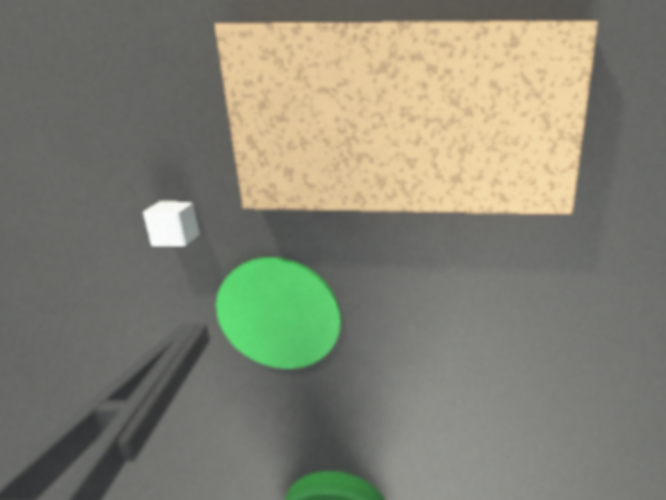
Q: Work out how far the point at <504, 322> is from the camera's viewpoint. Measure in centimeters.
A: 33.4
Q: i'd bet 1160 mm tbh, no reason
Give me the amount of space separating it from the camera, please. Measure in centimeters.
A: 33.4
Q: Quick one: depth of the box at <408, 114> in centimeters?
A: 27.3
